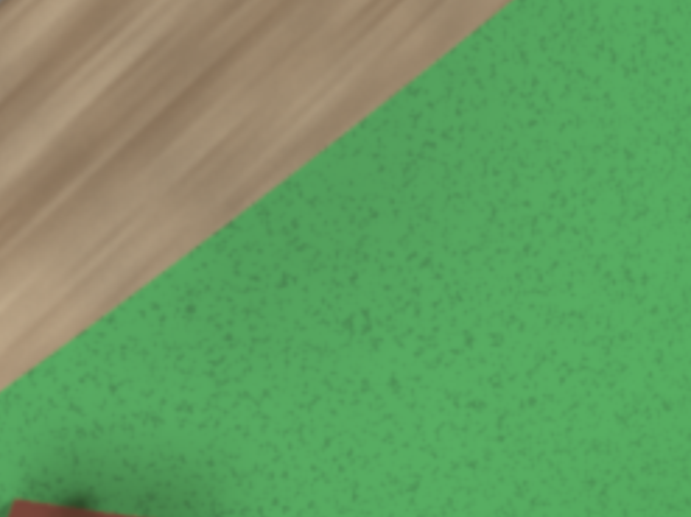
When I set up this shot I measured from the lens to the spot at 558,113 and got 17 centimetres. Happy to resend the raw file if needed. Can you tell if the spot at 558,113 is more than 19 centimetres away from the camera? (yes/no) No
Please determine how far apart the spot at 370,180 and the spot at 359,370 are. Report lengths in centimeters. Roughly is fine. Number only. 4
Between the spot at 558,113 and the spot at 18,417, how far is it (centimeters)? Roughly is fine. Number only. 13
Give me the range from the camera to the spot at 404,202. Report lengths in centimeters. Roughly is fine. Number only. 16
